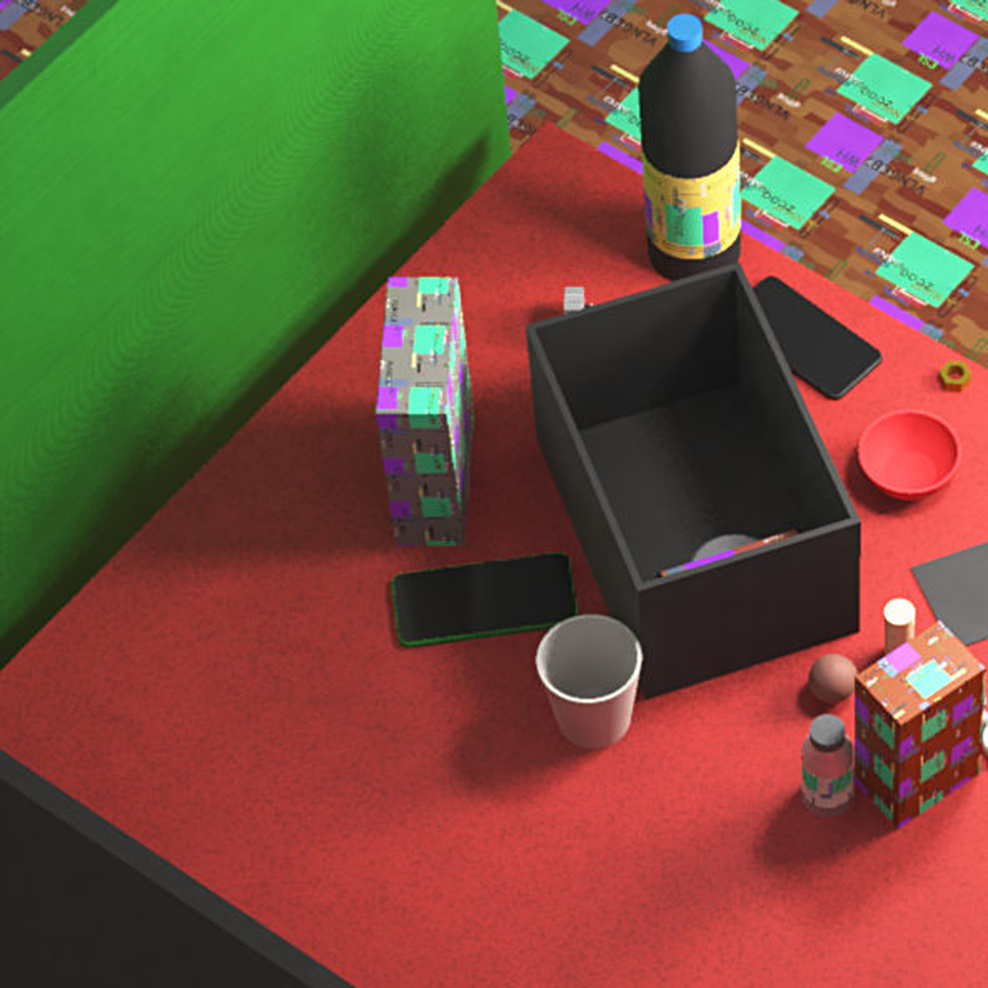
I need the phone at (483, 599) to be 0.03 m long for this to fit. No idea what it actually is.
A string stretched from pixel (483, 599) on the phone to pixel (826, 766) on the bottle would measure 0.38 m.
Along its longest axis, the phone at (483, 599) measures 0.16 m.
